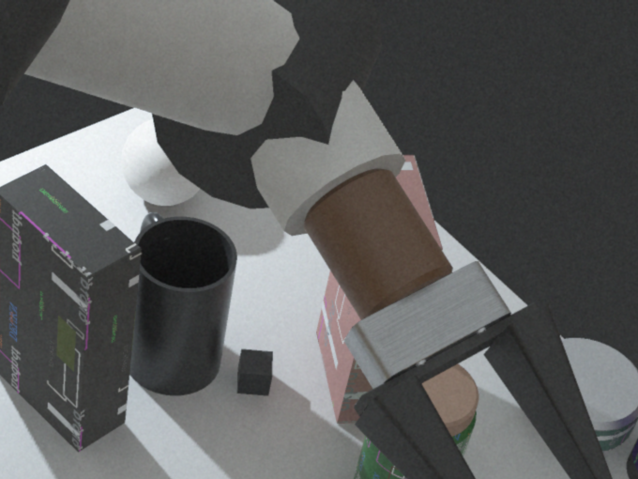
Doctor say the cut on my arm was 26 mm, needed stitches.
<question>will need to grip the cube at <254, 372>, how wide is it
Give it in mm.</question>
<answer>Approx. 24 mm.</answer>
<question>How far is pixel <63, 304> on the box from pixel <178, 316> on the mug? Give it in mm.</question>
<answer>Approx. 95 mm.</answer>
